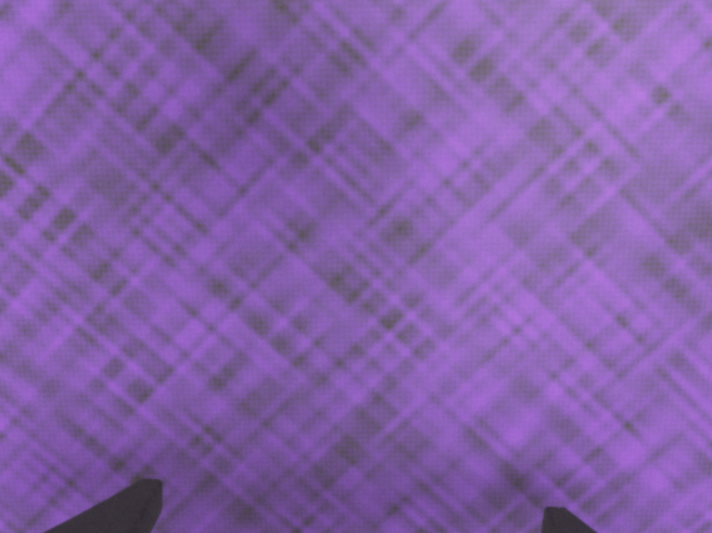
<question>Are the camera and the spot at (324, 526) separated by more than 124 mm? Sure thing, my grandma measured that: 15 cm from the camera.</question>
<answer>Yes.</answer>
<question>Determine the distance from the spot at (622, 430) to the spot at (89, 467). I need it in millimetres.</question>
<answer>97</answer>
